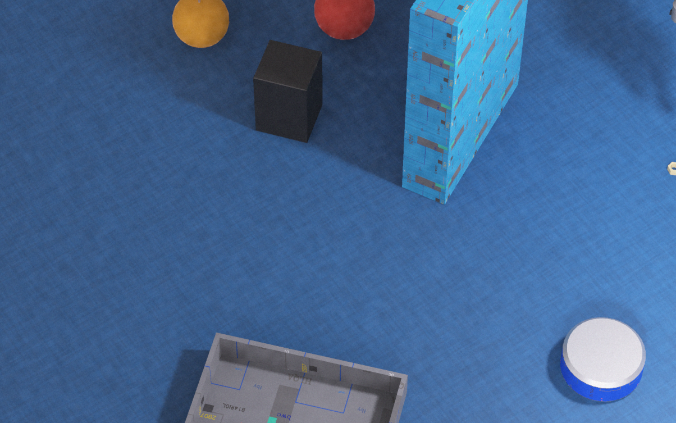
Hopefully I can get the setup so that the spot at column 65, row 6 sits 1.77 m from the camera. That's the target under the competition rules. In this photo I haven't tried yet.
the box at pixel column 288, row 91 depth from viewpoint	2.19 m.
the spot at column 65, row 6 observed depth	2.38 m.
